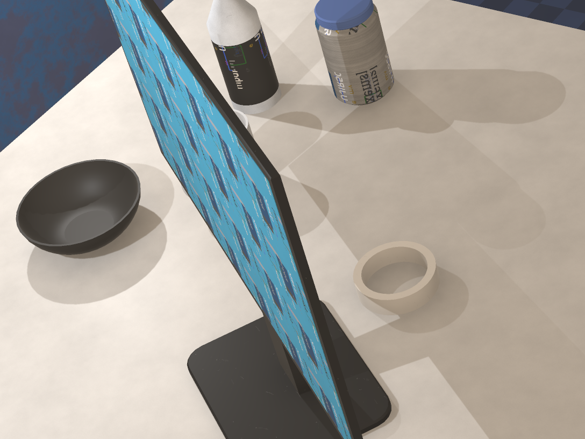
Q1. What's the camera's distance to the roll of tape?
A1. 1.84 metres.

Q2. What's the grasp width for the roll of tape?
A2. The roll of tape: about 0.09 metres.

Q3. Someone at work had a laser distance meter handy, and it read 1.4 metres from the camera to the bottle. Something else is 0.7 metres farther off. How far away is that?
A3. Going by the figure you gave, it's 2.1 metres.

